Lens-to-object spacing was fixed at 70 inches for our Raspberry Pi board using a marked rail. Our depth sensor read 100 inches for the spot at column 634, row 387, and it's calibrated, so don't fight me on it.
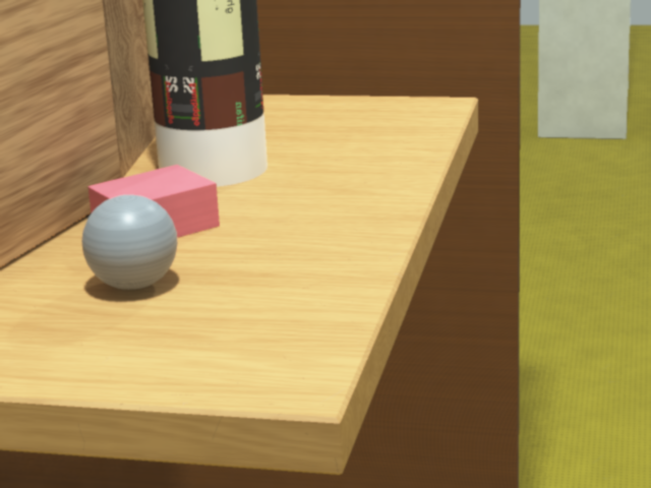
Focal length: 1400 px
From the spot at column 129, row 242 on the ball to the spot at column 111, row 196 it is 4 inches.
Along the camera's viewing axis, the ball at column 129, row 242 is 29 inches out.
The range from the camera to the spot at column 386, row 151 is 39 inches.
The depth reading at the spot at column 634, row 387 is 100 inches.
